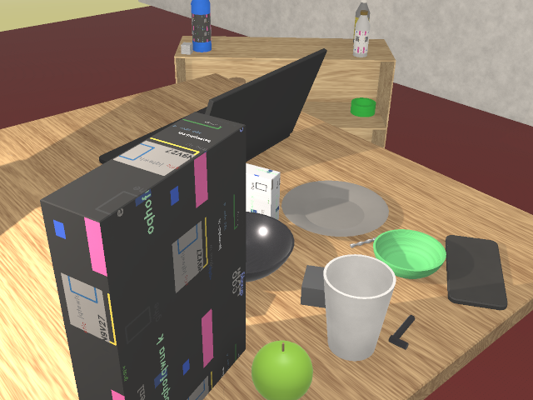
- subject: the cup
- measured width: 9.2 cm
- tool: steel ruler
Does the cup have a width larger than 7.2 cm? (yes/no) Yes
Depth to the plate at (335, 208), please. About 131.7 cm
